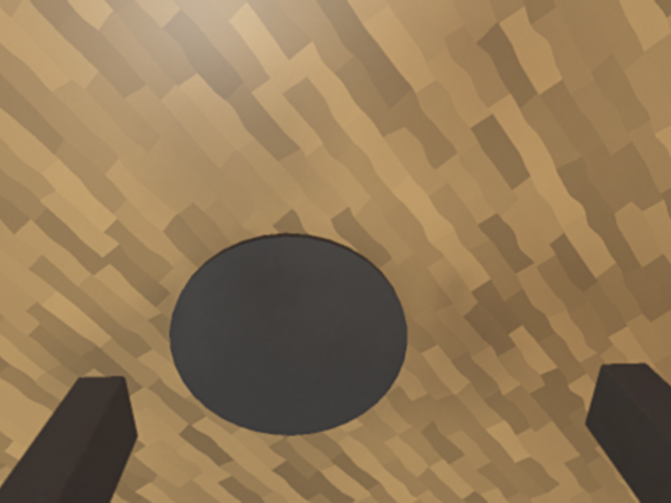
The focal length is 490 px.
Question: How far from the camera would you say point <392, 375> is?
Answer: Approx. 20.9 centimeters.

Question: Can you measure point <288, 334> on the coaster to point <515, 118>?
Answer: Approx. 11.7 centimeters.

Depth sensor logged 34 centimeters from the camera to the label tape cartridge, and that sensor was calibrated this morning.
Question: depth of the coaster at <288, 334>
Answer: Approx. 19.7 centimeters.

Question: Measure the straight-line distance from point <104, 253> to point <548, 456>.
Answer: Approx. 22.1 centimeters.

